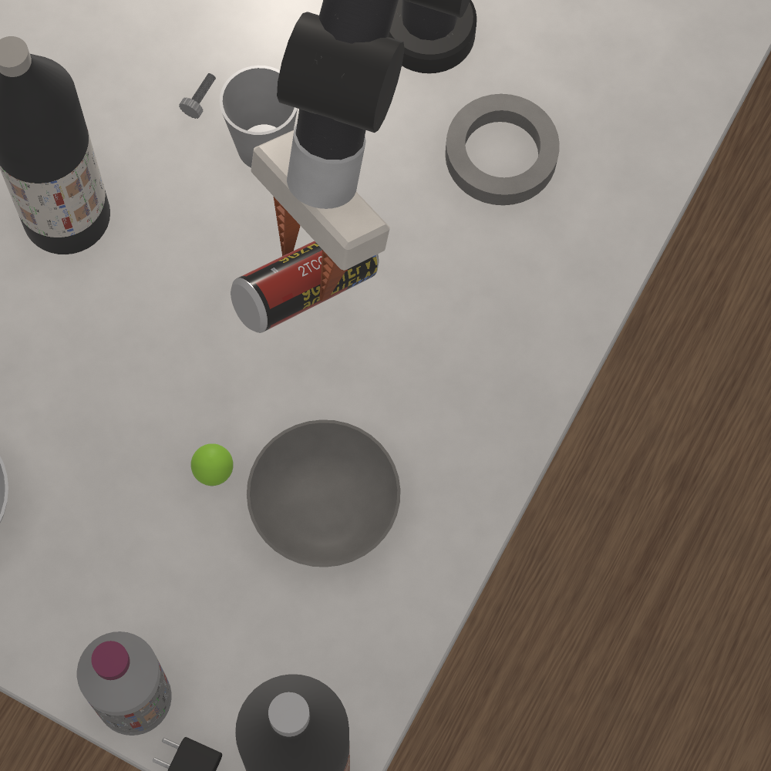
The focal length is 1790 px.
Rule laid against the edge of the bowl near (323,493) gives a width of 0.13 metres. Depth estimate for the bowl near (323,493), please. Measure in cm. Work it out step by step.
Physical span = 13.0 cm, as given
Edge pixels: (255, 527), (391, 459)
Apparent span = sqrt((391 - 255)^2 + (527 - 459)^2) = 152 px
Depth = focal length * physical span / apparent span = 1790 * 13.0 / 152 = 153.1 cm
